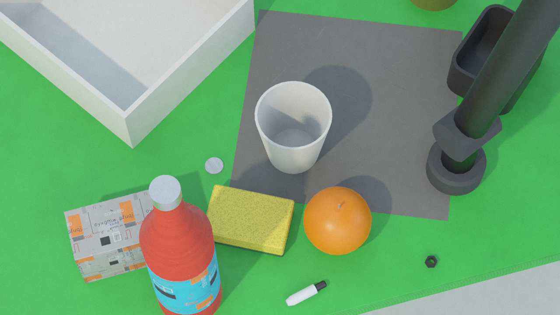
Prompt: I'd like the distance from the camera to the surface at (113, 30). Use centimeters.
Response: 150.3cm

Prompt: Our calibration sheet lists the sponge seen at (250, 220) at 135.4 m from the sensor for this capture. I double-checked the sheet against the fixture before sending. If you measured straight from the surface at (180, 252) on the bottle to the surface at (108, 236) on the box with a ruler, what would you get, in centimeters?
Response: 17.5cm

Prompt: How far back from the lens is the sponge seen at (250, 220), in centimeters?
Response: 135.4 m can't be right. It looks like about 135.4cm.

